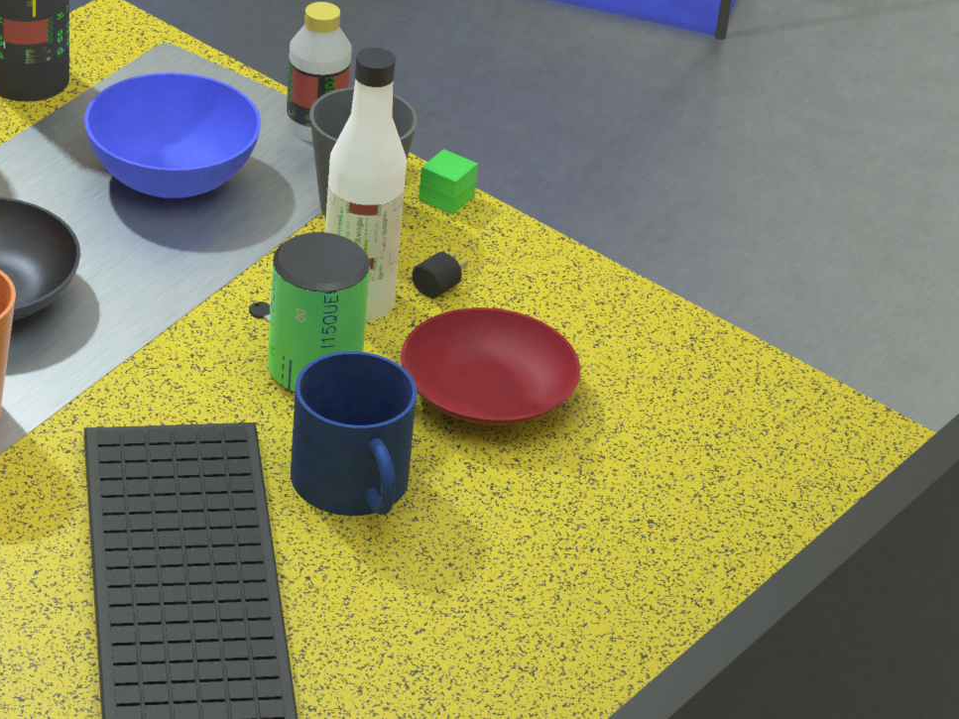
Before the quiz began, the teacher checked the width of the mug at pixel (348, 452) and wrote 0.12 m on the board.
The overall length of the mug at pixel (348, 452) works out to 0.17 m.
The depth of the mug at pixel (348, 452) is 2.67 m.
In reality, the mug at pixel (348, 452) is 0.12 m wide.
